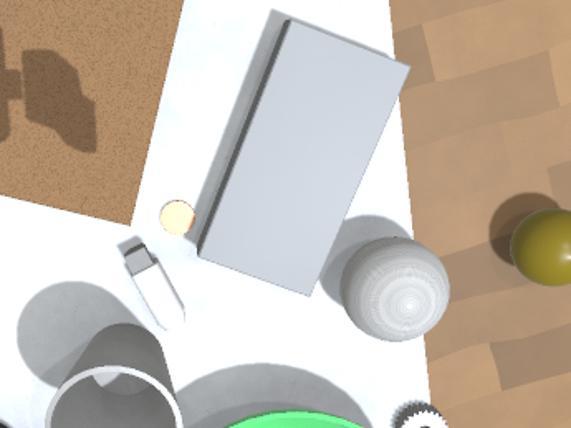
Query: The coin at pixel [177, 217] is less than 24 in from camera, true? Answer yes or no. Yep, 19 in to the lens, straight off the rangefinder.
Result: yes
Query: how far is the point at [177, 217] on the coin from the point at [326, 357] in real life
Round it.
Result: 6 in
